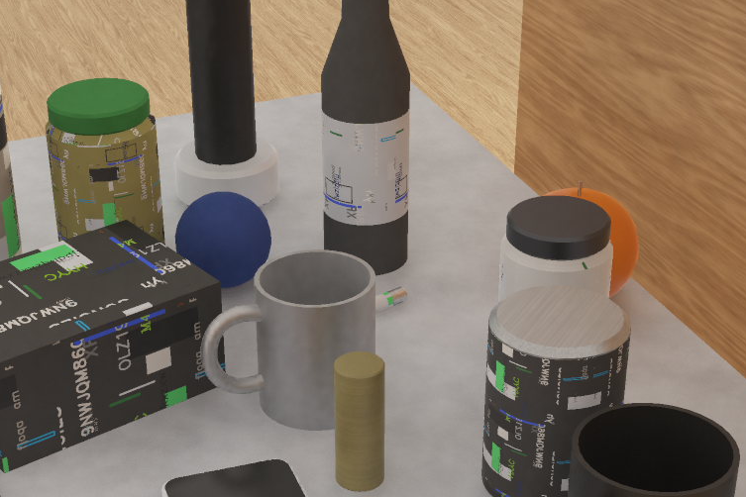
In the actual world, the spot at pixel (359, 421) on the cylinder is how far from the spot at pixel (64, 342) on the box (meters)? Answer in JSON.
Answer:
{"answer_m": 0.176}
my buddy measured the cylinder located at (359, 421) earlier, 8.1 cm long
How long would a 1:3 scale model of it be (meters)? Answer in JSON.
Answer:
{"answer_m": 0.027}
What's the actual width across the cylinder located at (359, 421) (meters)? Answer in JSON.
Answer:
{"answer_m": 0.027}
